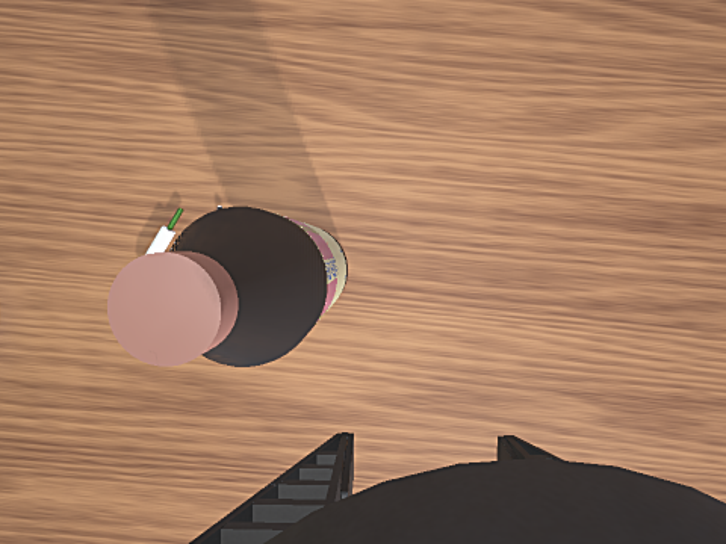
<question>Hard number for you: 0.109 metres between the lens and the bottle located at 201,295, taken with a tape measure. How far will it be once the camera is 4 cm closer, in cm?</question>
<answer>6.9</answer>
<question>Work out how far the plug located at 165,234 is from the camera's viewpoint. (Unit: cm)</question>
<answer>30.3</answer>
